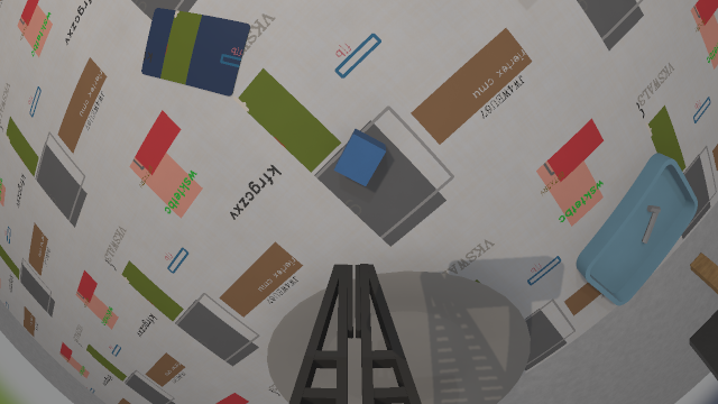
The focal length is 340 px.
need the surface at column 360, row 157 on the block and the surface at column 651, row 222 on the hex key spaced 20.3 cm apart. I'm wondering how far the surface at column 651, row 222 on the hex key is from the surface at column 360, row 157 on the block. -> 28.3 cm
